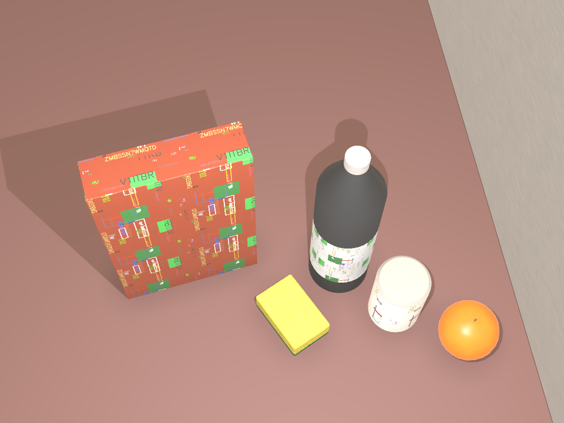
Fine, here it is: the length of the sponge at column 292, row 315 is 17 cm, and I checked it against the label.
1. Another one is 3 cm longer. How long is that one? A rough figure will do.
20 cm
